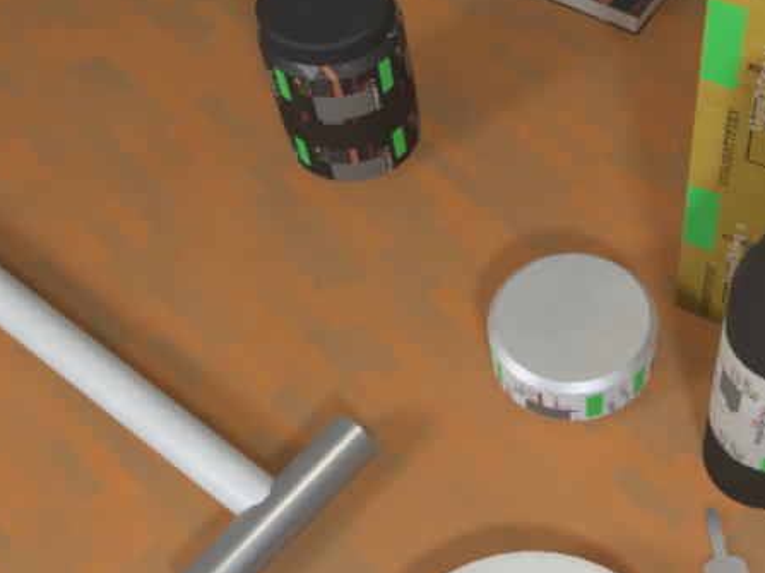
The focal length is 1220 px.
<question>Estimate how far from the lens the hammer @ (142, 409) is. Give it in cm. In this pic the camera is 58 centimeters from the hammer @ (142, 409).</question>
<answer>58</answer>
